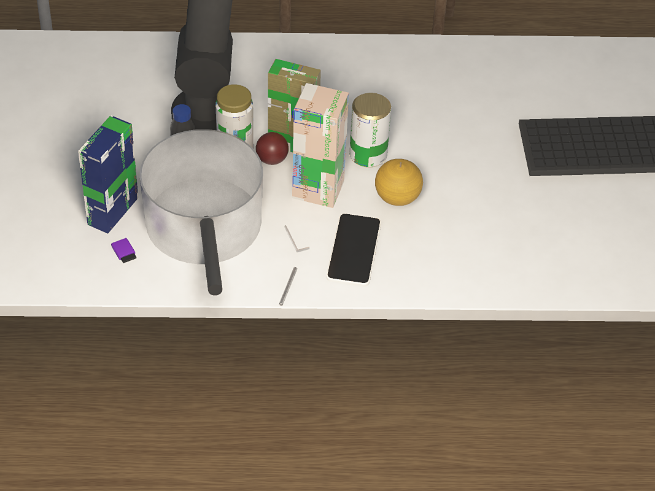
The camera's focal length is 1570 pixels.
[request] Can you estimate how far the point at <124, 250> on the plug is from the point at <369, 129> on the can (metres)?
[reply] 0.46 metres
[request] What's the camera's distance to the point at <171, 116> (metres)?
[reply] 2.76 metres
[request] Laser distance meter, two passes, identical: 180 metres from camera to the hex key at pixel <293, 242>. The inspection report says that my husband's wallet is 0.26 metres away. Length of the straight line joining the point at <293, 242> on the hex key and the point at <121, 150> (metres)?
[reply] 0.32 metres
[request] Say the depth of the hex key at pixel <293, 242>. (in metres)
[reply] Roughly 2.6 metres. The 180 metres figure must have the wrong number or unit.
